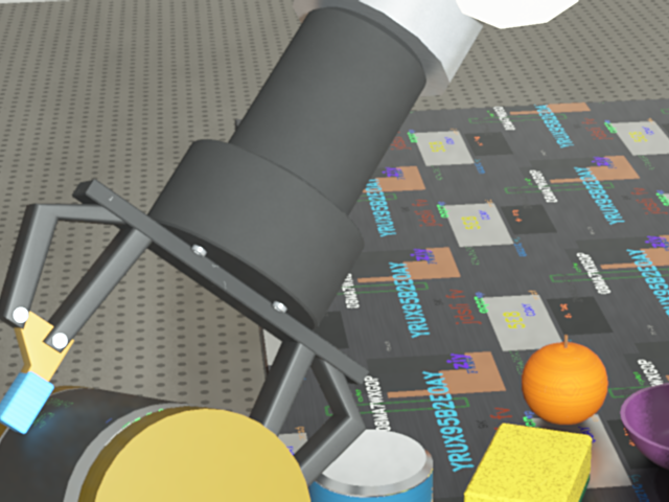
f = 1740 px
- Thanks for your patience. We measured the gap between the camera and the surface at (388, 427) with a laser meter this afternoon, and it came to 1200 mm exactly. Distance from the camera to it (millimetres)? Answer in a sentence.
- The distance from the camera to the surface at (388, 427) is 1200 mm.
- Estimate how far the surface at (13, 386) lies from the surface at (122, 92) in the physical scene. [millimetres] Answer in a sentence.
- Measured point to point, the surface at (122, 92) and the surface at (13, 386) are 3674 mm apart.
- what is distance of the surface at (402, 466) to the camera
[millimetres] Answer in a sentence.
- The range from the camera to the surface at (402, 466) is 945 mm.
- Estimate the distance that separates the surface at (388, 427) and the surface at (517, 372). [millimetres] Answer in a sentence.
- The vector from the surface at (388, 427) to the surface at (517, 372) has a length of 125 mm.
